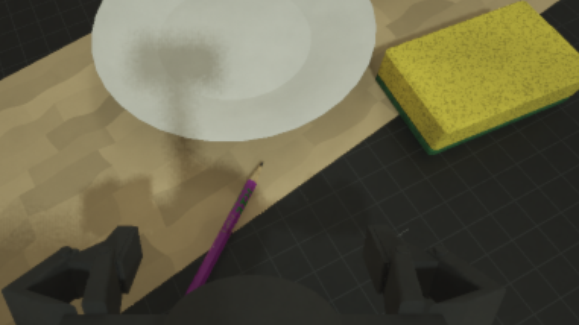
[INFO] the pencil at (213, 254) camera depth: 22.1 centimeters
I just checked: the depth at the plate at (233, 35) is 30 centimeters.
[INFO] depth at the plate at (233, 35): 30 centimeters
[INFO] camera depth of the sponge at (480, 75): 25.9 centimeters
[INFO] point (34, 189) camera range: 23.4 centimeters
